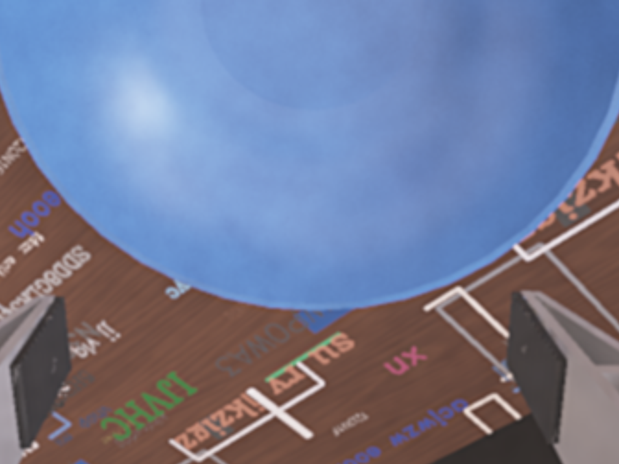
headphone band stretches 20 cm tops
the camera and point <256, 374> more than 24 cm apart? yes
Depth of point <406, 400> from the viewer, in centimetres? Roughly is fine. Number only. 38
